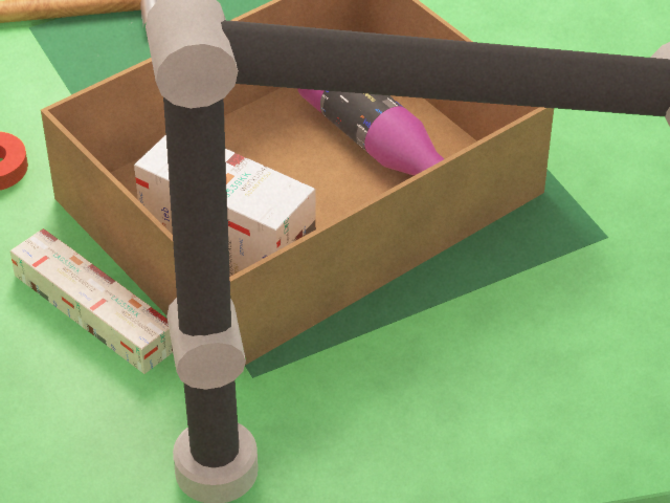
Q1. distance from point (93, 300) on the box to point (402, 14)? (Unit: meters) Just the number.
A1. 0.47

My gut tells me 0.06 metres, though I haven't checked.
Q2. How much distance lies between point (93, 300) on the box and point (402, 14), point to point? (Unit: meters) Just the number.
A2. 0.47

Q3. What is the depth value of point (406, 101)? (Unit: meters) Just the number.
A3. 1.87

